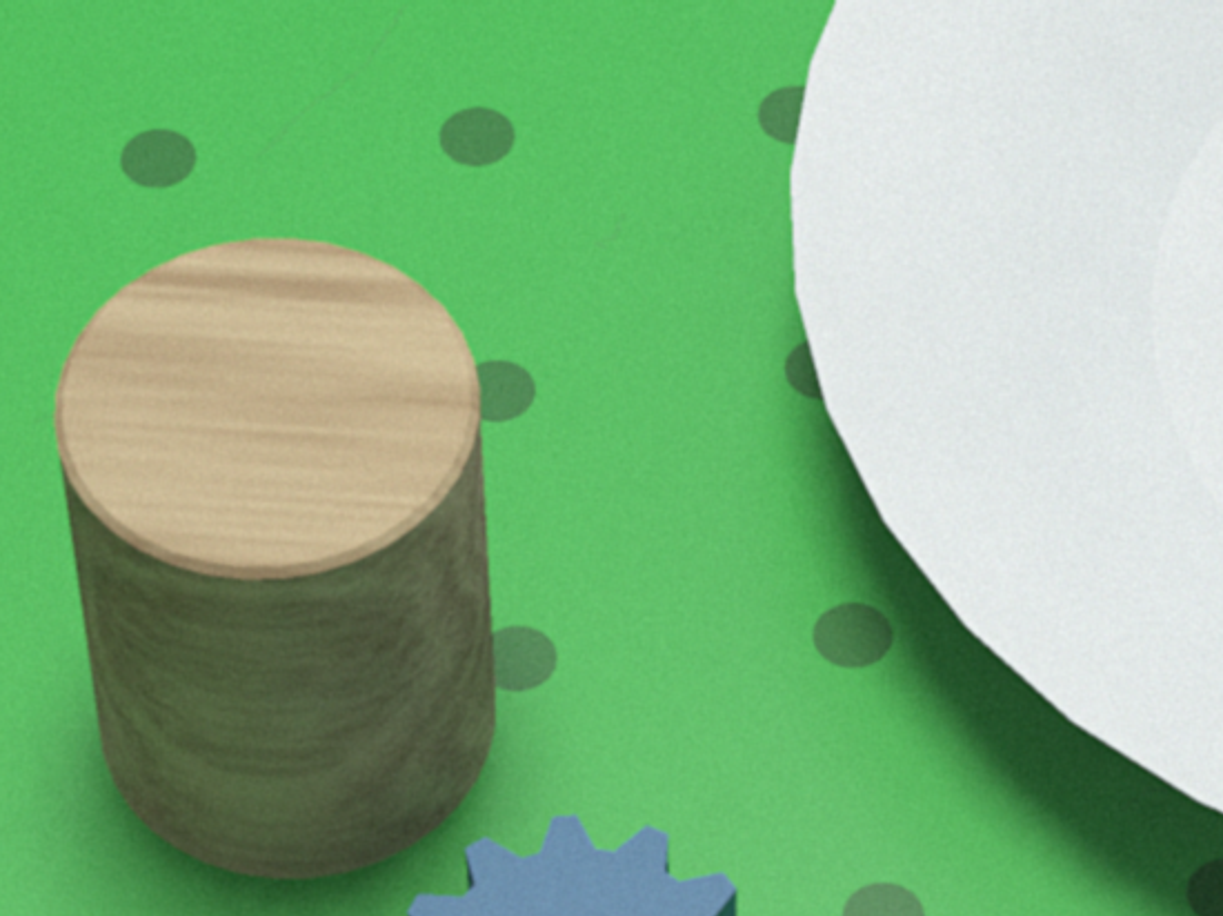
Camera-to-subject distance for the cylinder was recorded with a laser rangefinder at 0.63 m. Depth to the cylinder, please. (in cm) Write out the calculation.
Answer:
Distance from the camera = 63.0 cm, as given
There's nothing to calculate: the depth is 63.0 cm.
